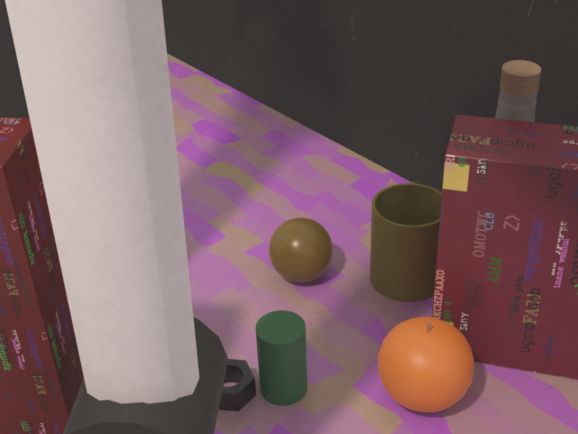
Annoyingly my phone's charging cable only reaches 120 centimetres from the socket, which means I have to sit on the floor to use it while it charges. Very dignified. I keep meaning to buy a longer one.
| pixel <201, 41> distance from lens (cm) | 130 |
